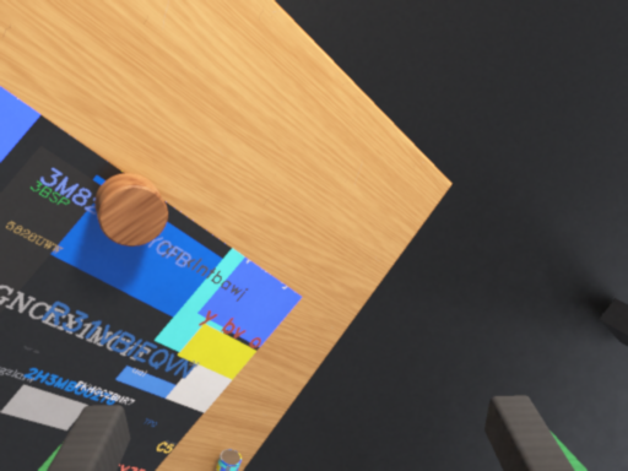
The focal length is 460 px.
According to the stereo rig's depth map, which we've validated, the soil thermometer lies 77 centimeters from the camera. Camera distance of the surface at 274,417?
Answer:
about 46.2 centimeters
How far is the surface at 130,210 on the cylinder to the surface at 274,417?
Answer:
about 27.8 centimeters
